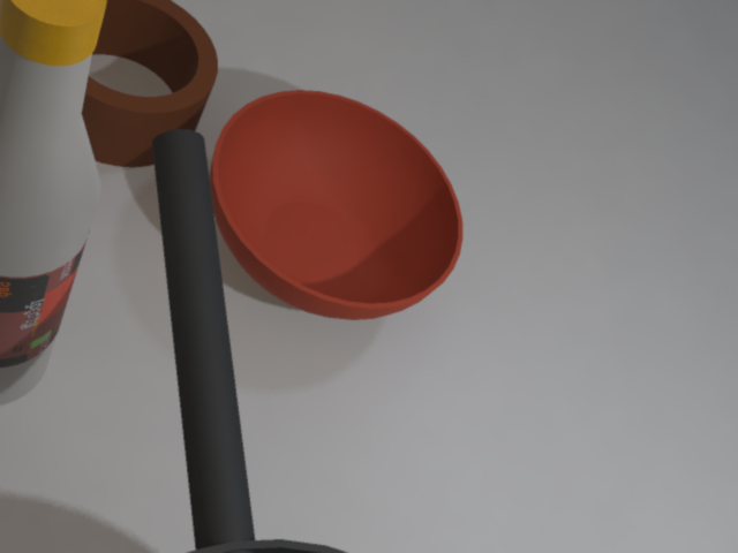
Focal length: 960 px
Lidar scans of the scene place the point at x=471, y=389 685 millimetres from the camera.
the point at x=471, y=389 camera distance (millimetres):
685
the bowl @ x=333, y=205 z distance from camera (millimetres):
720
